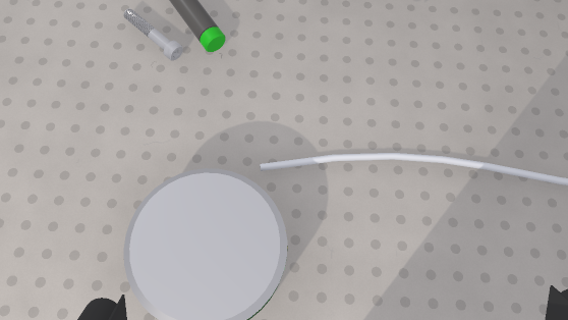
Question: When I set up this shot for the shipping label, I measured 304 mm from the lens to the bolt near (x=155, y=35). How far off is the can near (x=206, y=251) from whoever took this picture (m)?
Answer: about 0.231m

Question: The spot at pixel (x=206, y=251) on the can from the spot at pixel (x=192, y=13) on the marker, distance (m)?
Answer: about 0.165m

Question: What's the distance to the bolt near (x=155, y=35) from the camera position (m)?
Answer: 0.304m

